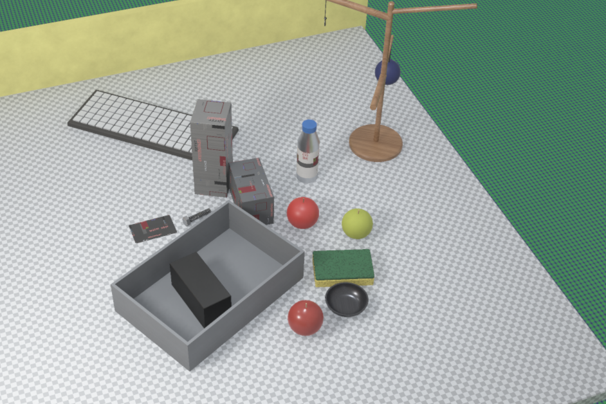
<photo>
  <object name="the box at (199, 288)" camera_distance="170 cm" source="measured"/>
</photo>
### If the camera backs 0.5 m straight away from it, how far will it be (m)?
2.2 m

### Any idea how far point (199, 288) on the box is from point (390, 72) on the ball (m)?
0.65 m

